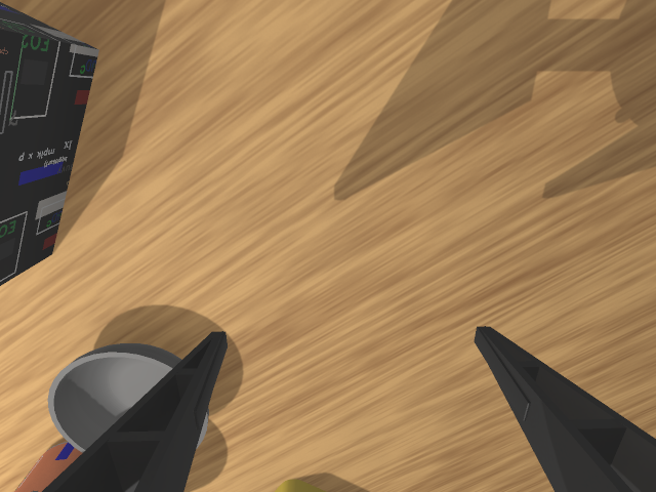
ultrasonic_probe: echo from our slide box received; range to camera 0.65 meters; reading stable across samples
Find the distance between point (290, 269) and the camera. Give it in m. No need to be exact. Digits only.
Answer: 0.2
